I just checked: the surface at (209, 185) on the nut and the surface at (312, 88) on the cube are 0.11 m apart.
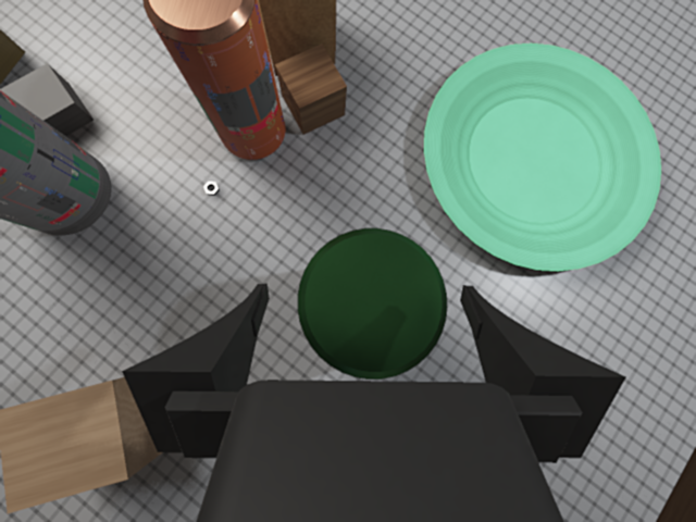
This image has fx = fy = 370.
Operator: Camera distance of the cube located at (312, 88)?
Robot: about 0.277 m
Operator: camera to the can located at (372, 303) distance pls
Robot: about 0.181 m
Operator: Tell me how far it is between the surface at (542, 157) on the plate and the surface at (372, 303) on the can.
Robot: about 0.229 m
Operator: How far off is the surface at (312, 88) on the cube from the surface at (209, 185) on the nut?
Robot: 0.11 m
